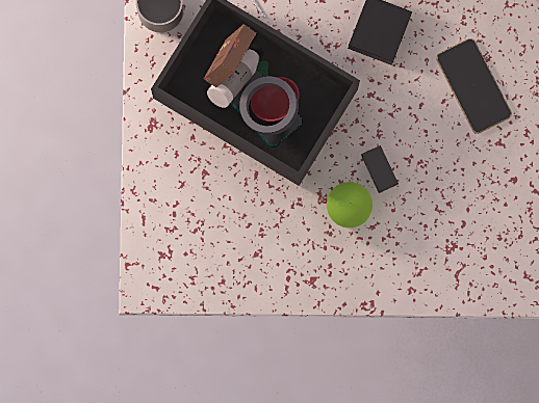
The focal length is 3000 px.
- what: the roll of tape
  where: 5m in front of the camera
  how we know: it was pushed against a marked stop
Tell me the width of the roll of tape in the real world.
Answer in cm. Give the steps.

Distance = 500.0 cm (from the question)
Edge pixels: (248, 85), (289, 126)
Size in the image = √((289 − 248)² + (126 − 85)²) = 58 px
Physical size = distance × size in the image / focal length = 500.0 × 58 / 3000 = 9.7 cm
